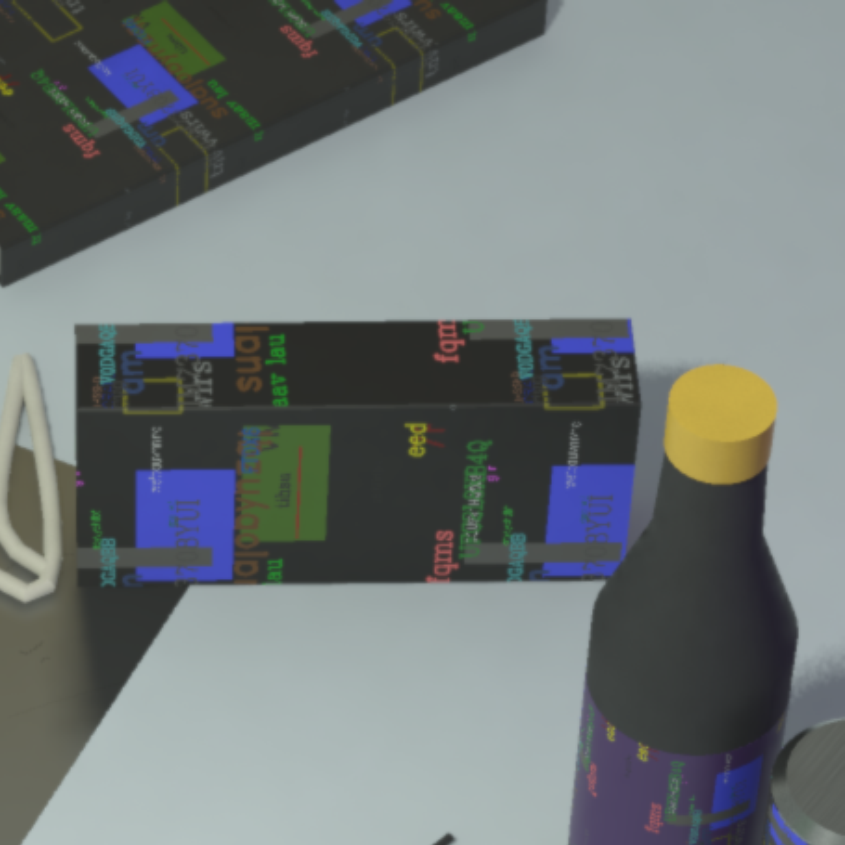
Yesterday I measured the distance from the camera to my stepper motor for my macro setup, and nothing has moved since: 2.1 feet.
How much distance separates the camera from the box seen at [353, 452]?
Roughly 5.3 feet from the viewpoint.
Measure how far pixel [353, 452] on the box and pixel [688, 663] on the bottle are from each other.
0.7 feet
